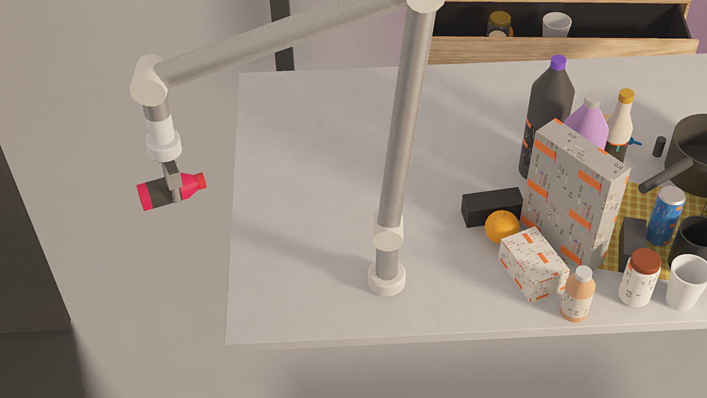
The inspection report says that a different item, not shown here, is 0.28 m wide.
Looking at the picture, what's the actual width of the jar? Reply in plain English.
The jar measures 0.06 m across.
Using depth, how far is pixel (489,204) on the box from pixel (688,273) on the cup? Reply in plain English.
Going straight from pixel (489,204) on the box to pixel (688,273) on the cup covers 0.41 m.
